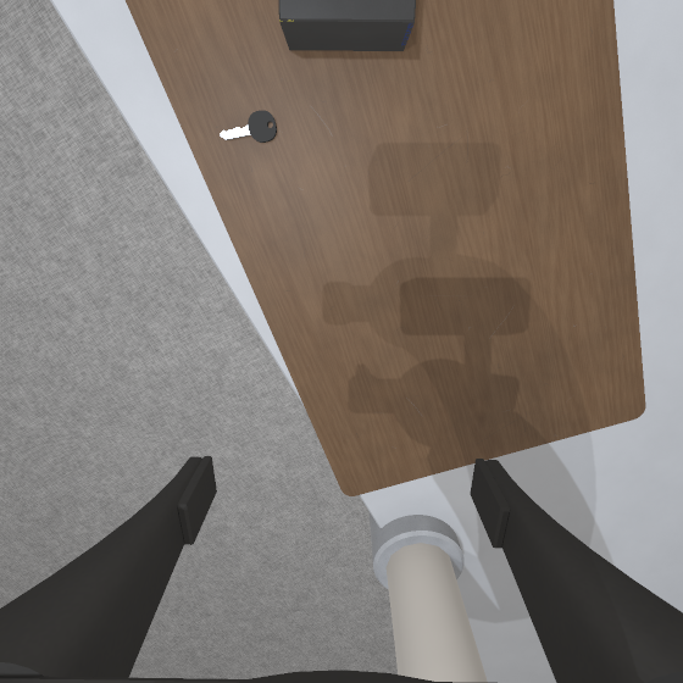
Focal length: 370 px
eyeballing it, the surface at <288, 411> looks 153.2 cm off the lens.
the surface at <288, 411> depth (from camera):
111.9 cm
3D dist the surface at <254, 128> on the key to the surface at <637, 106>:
25.6 cm
